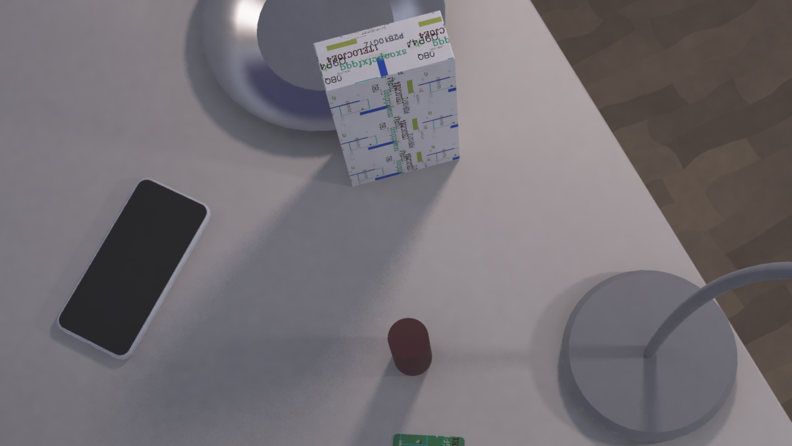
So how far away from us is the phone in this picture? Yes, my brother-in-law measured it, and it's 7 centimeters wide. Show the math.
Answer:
Actual size ≈ 7.0 cm (given)
Edge pixels: (99, 247), (169, 288)
Size in the image = √((169 − 99)² + (288 − 247)²) = 81 px
Focal length ≈ 1230 px
Depth = focal length × actual size ÷ size in the image = 1230 × 7.0 ÷ 81 = 106.3 cm
